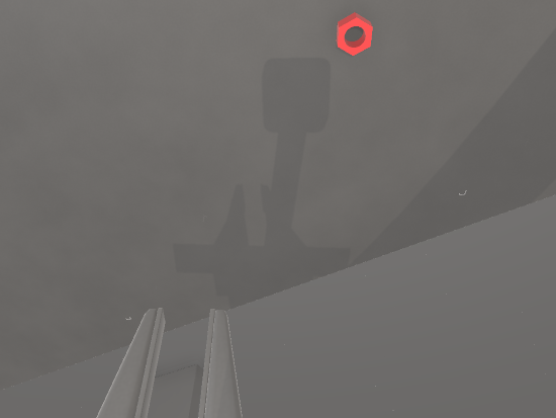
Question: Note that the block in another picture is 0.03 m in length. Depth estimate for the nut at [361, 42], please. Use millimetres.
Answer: 245 mm

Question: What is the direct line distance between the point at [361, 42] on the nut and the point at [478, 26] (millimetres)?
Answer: 58 mm

